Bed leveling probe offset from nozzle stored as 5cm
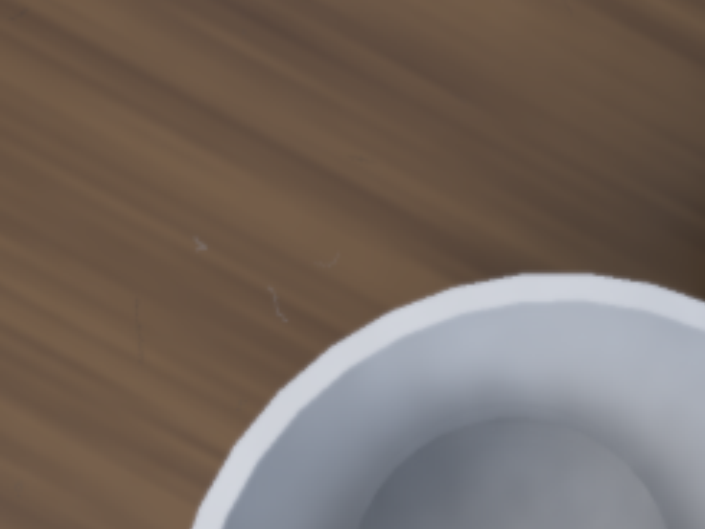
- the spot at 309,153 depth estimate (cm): 26
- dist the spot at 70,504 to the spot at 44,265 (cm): 4
